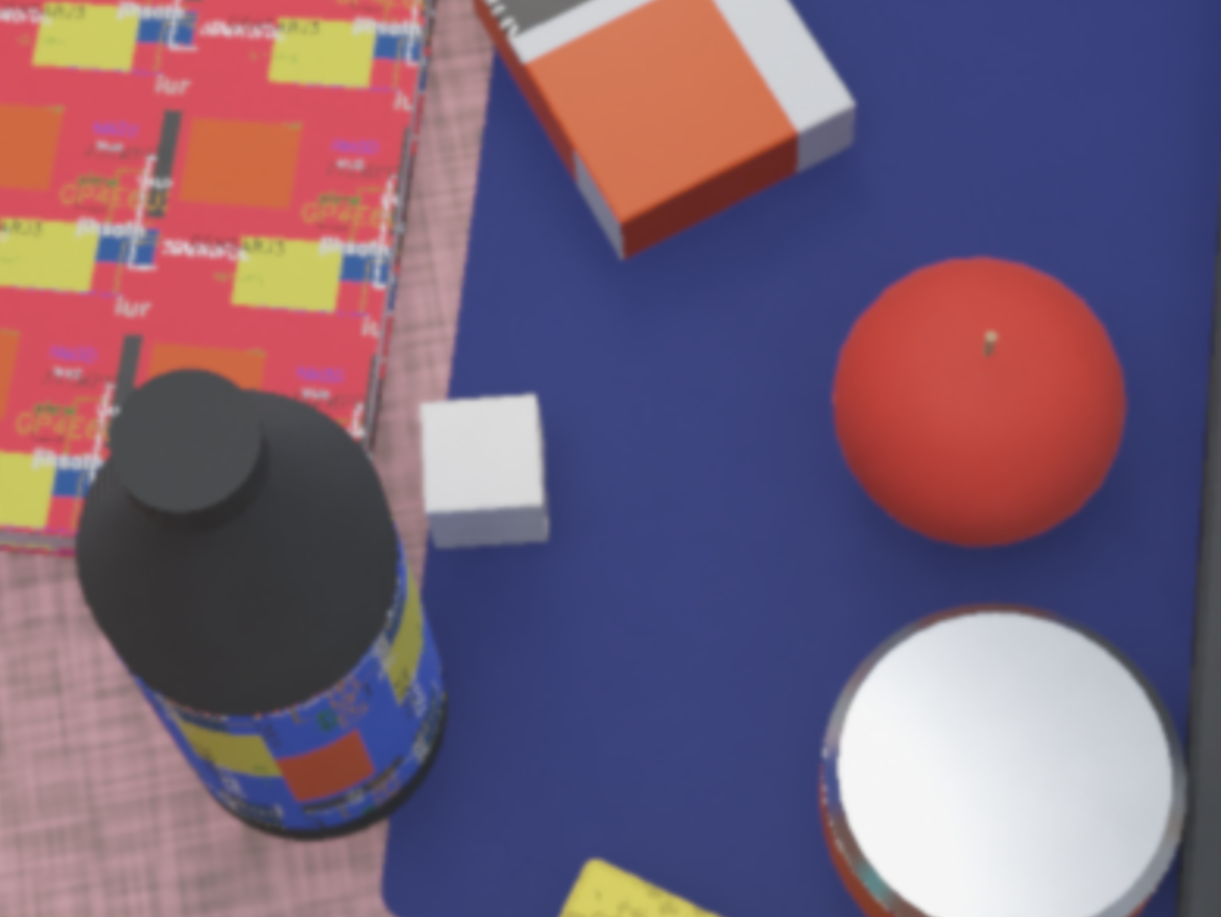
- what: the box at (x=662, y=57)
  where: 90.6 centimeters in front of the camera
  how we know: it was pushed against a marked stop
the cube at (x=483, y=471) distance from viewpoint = 85.3 centimeters.
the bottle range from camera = 69.1 centimeters.
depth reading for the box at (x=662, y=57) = 90.6 centimeters.
